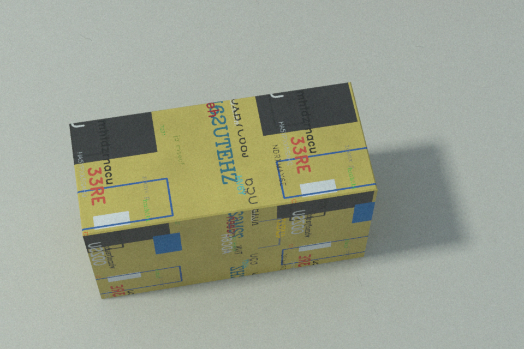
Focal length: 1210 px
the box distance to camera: 25 inches
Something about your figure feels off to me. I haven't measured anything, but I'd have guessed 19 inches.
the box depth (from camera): 25 inches
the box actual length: 6.1 inches
